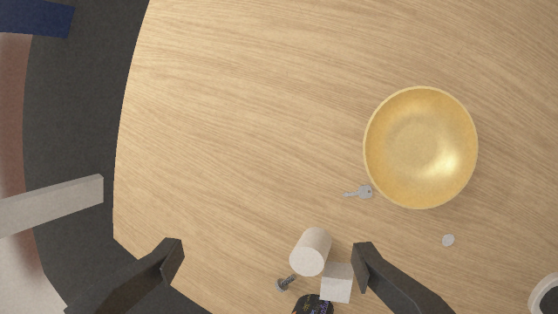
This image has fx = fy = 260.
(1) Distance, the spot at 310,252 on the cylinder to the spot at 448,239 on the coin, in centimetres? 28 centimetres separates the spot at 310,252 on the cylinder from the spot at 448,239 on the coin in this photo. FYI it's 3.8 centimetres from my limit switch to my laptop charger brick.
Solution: 28 cm
